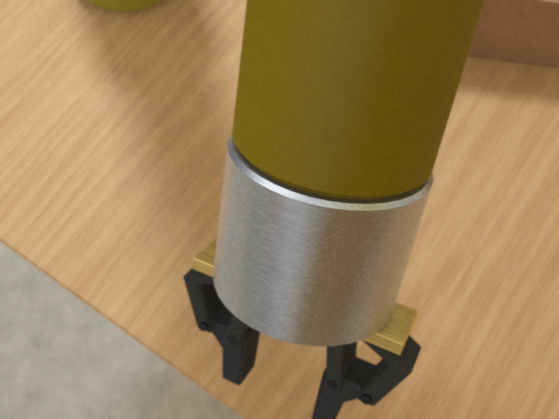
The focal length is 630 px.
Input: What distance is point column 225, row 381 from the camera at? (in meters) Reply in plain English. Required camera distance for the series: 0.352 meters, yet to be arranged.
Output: Close to 0.415 meters.
